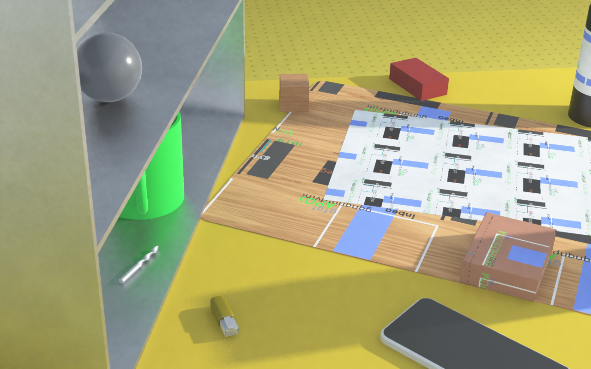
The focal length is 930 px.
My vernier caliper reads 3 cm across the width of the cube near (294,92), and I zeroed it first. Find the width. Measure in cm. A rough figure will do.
3 cm
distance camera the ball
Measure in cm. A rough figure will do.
About 65 cm
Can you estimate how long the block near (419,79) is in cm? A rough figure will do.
About 7 cm
